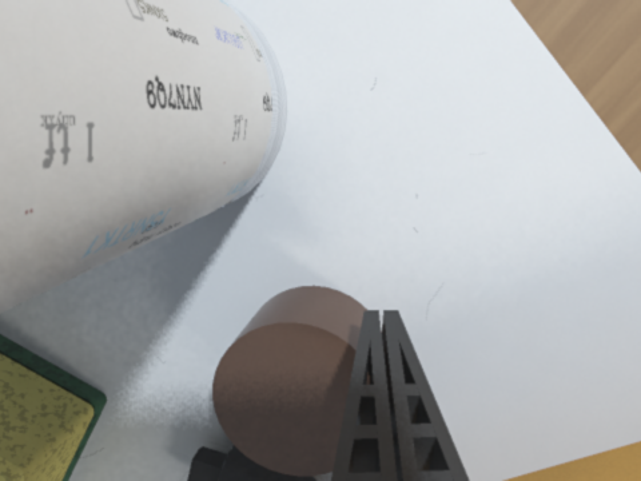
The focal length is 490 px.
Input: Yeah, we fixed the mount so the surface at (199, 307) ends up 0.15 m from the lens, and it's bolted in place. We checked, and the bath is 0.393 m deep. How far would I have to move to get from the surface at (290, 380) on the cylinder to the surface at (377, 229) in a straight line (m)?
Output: 0.046 m
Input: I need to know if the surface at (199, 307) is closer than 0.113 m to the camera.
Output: no
